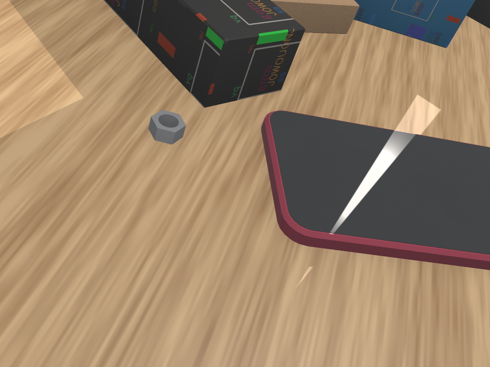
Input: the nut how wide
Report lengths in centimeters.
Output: Around 1.4 cm
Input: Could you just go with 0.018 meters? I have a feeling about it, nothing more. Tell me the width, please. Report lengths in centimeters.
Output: Around 1.4 cm
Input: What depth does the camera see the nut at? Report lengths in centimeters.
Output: Around 23.1 cm
